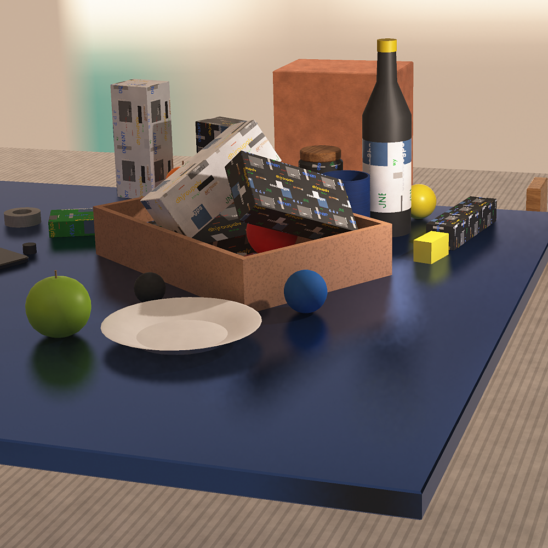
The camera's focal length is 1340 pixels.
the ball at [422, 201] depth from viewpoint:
2.16 metres
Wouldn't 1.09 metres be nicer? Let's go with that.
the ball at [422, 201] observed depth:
2.16 metres
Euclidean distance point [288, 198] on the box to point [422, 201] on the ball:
0.39 metres
